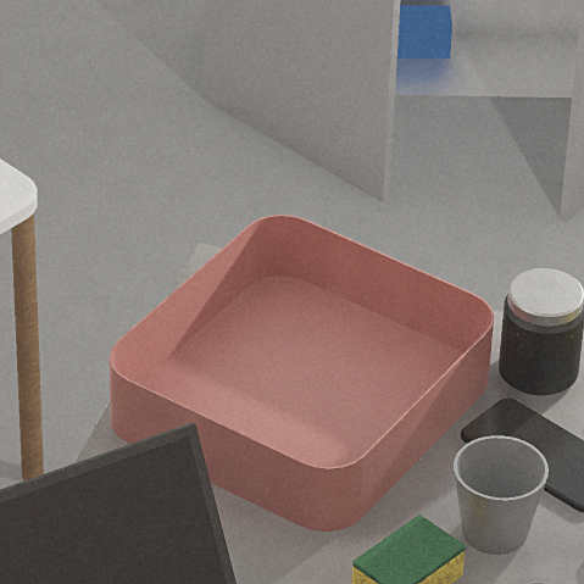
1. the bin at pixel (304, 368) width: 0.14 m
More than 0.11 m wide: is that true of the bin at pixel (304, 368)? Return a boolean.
True
